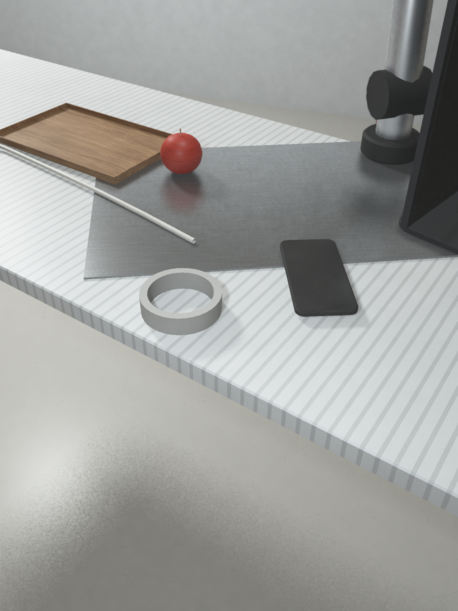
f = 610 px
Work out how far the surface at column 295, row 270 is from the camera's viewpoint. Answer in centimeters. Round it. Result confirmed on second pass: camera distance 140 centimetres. 140 centimetres
